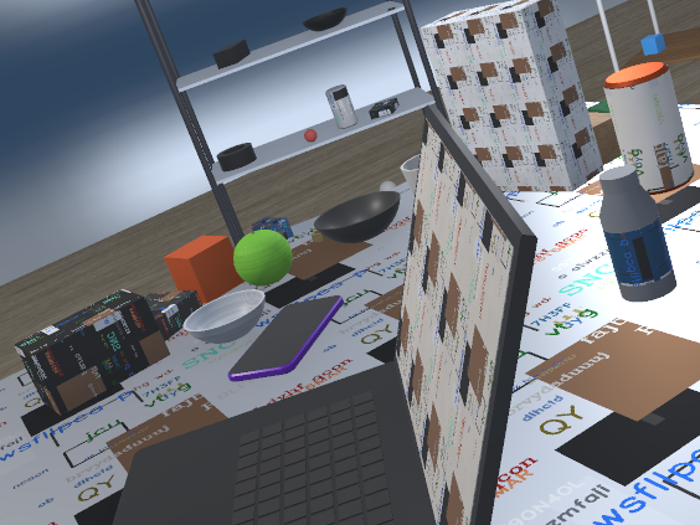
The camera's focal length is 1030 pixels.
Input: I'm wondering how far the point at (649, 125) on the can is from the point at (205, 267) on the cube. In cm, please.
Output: 52.5 centimetres
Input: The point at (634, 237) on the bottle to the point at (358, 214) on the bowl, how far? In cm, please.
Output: 52.5 centimetres
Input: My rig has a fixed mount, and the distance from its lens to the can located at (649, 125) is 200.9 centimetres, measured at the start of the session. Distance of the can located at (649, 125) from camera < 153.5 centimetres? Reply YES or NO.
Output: NO
